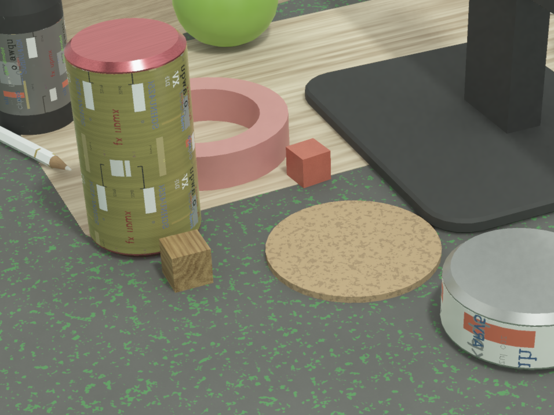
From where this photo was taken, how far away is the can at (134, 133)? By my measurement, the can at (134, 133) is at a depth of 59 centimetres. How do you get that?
Distance from the camera ~ 59.0 cm, as given
Answer: 59.0 cm
